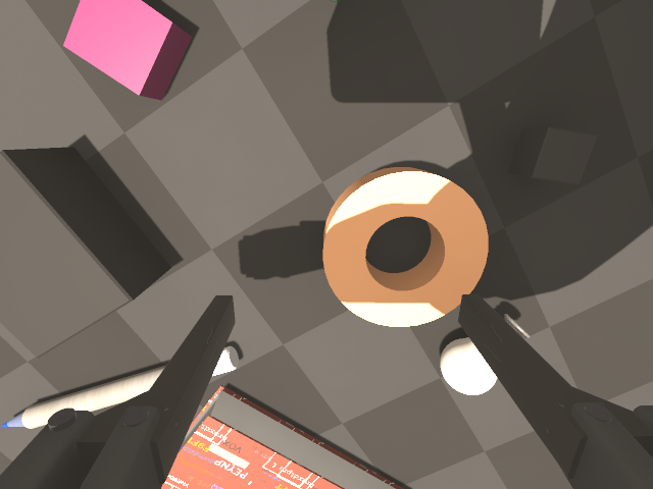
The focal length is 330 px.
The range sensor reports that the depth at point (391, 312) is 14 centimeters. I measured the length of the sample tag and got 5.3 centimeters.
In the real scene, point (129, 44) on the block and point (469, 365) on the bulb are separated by 18 centimeters, point to point.
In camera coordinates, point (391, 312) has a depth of 14 centimeters.
